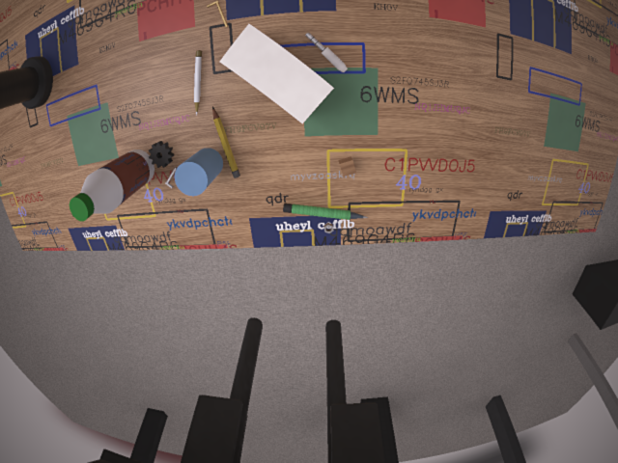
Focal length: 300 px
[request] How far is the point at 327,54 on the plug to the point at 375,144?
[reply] About 13.1 cm.
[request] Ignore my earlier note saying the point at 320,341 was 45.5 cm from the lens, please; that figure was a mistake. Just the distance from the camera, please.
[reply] The depth is 174.1 cm.
